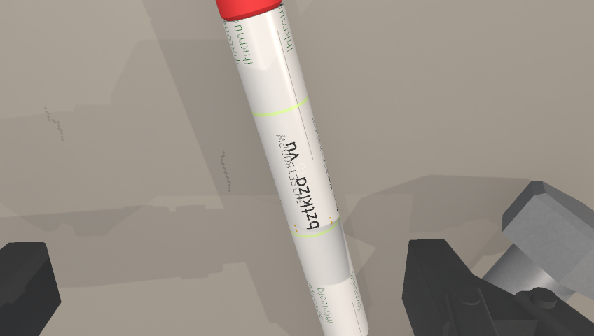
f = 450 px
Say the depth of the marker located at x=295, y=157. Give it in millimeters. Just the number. 111
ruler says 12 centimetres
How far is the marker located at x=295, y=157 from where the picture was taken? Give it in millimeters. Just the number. 120
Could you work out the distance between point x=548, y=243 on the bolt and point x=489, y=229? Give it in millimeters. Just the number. 30
